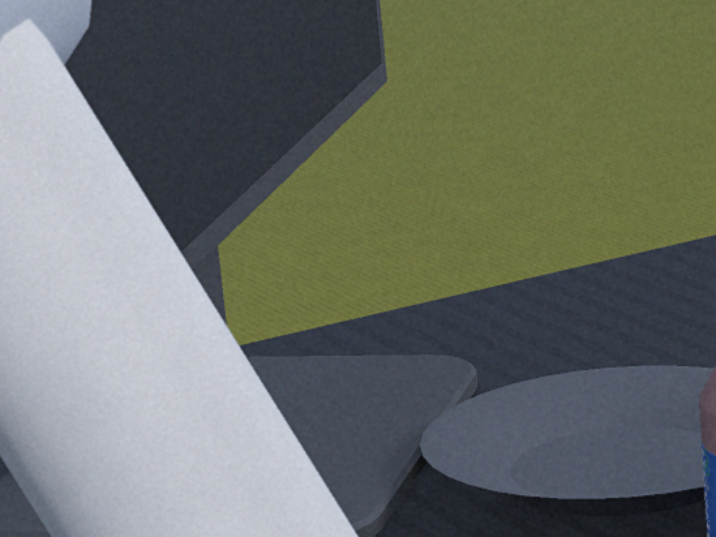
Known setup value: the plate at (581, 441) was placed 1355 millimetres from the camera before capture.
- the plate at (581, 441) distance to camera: 1355 millimetres
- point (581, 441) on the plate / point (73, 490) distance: 670 millimetres
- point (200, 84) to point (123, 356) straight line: 647 millimetres
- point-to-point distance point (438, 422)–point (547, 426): 49 millimetres
